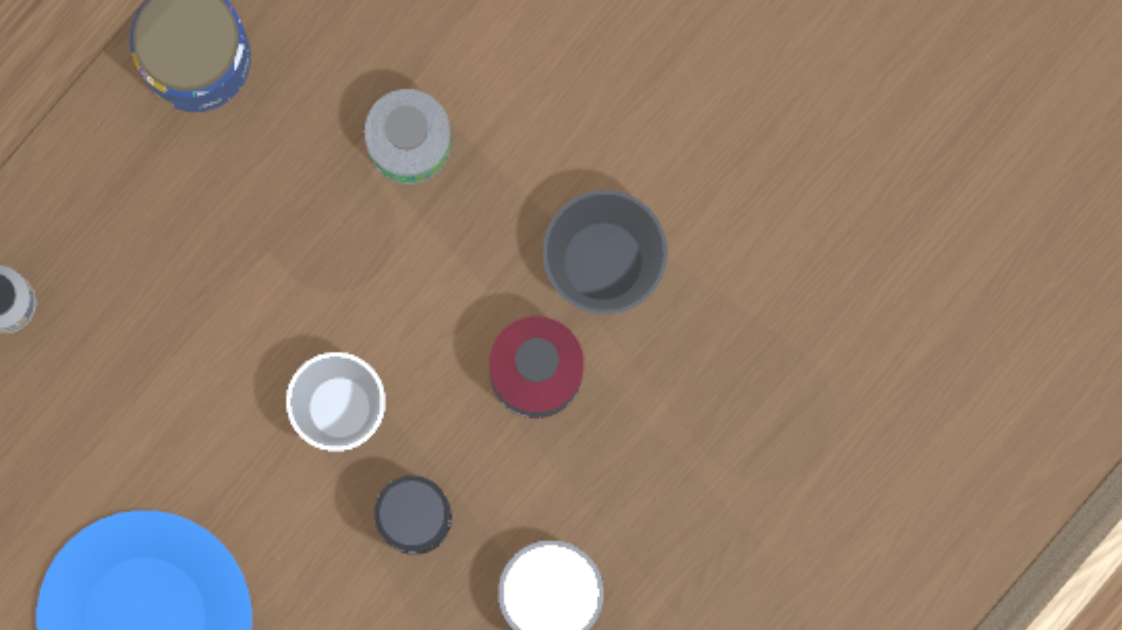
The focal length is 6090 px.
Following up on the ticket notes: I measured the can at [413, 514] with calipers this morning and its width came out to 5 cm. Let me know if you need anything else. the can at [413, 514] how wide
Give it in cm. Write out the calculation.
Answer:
Actual size = 5.0 cm (as stated)
No estimate is needed, so the answer is 5.0 cm.
